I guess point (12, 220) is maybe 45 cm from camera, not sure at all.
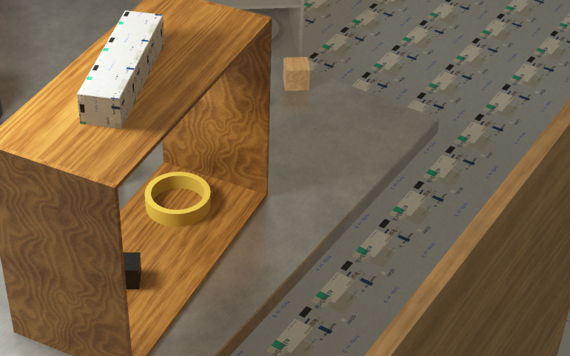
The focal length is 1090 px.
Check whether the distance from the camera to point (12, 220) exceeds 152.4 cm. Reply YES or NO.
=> NO
